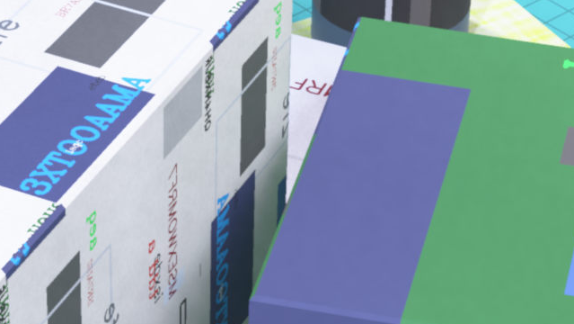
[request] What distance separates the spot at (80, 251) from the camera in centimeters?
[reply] 42.5 centimeters
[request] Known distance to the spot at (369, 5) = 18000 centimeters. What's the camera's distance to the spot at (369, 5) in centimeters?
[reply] It looks closer to 81.1 centimeters, so I'd double-check that 18000 centimeters.
